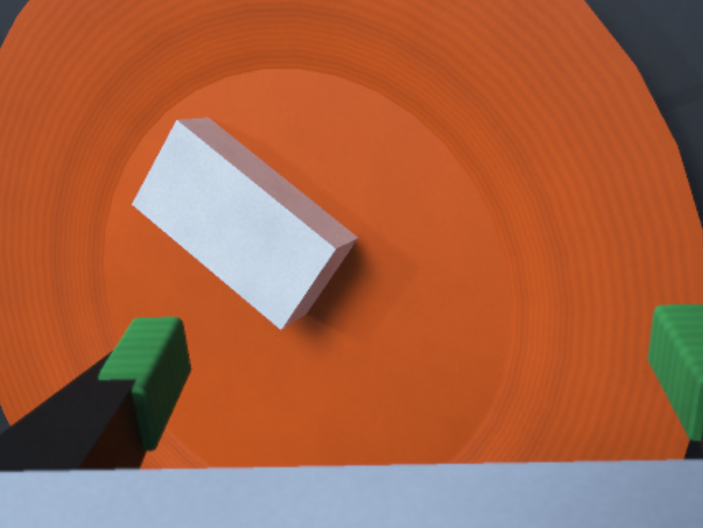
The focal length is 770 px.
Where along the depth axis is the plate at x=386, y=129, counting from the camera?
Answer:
The z-distance from the camera to the plate at x=386, y=129 is 23 centimetres.
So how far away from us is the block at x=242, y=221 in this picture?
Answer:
The block at x=242, y=221 has a depth from the camera of 23.6 centimetres.
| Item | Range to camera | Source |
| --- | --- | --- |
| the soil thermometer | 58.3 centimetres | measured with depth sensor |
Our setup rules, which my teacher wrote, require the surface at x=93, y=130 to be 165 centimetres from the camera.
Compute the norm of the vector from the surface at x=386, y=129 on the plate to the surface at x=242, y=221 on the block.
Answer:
A string stretched from the surface at x=386, y=129 on the plate to the surface at x=242, y=221 on the block would measure 5.1 centimetres.
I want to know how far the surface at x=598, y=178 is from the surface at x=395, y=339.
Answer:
From the surface at x=598, y=178 to the surface at x=395, y=339 it is 8.1 centimetres.
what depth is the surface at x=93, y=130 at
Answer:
The surface at x=93, y=130 sits 26.6 centimetres from the camera.
